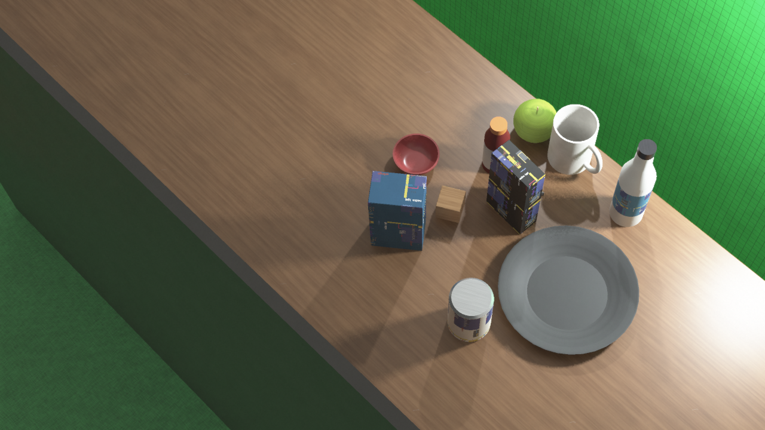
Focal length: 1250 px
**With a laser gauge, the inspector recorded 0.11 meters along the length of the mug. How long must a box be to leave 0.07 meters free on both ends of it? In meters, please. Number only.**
0.25

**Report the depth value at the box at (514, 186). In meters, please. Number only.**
1.8

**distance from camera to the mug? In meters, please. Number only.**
1.95

